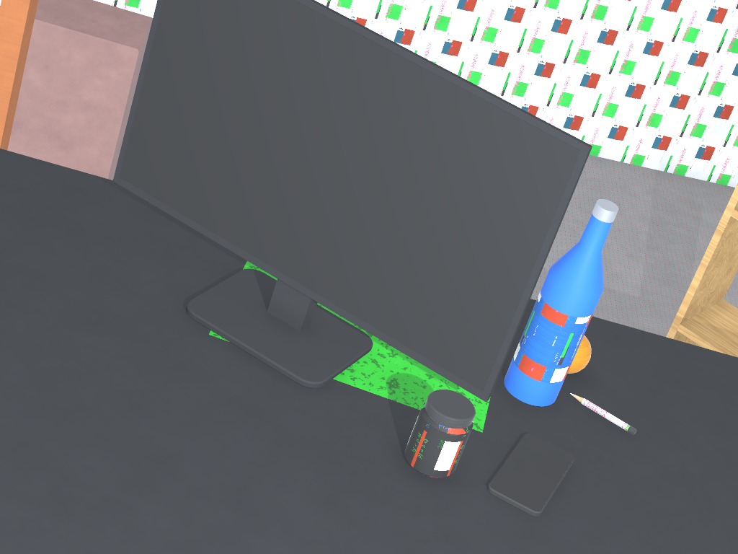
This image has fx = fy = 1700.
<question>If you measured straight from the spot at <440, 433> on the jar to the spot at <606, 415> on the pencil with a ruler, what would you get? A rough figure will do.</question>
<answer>0.4 m</answer>
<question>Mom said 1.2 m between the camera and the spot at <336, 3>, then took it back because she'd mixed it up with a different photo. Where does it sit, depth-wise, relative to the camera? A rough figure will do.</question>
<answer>5 m</answer>
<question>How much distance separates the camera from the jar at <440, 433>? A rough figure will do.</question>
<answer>2.1 m</answer>
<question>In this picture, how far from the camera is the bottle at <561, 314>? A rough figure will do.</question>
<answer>2.2 m</answer>
